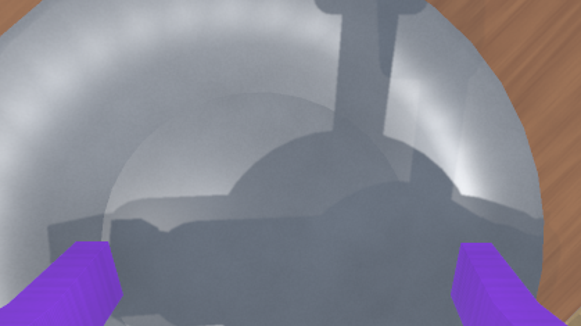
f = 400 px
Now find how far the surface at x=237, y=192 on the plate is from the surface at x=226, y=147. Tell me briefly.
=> About 1.5 cm.
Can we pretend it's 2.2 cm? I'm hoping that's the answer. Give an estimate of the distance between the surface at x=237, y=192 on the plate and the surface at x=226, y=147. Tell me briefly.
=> I get 1.5 cm.
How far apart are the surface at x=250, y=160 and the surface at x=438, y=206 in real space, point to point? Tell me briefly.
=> I get 6.8 cm.
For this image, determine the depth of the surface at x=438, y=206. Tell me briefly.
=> About 13.5 cm from the camera.
